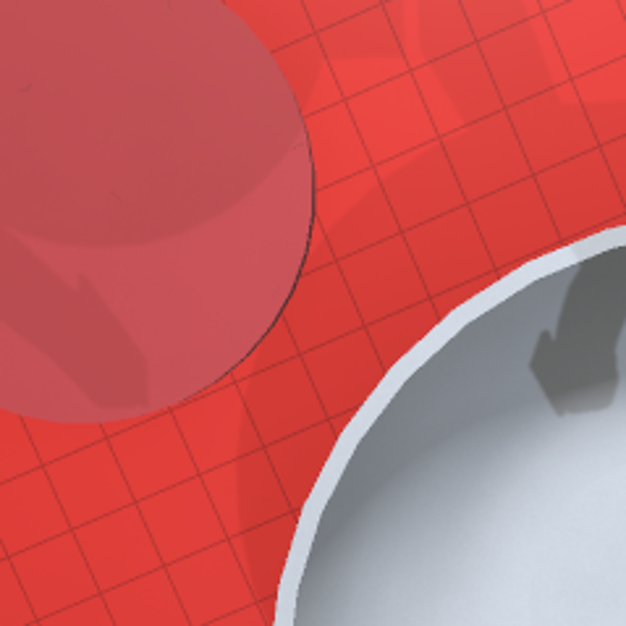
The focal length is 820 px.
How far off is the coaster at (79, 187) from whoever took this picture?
17.6 centimetres or so.
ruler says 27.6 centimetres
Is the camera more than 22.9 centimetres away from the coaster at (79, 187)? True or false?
true
